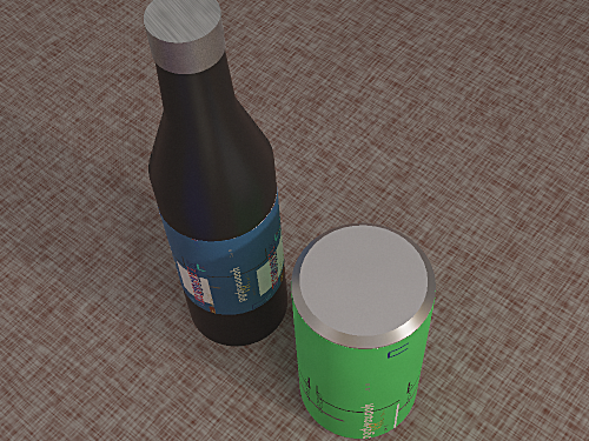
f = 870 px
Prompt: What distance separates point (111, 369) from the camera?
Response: 507 mm

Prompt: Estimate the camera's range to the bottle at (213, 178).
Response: 387 mm

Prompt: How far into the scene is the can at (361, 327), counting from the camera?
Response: 381 mm

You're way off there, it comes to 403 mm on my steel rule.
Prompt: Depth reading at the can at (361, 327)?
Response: 403 mm

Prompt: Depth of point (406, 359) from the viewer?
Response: 428 mm

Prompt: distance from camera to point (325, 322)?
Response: 405 mm

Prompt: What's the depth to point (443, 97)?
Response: 651 mm

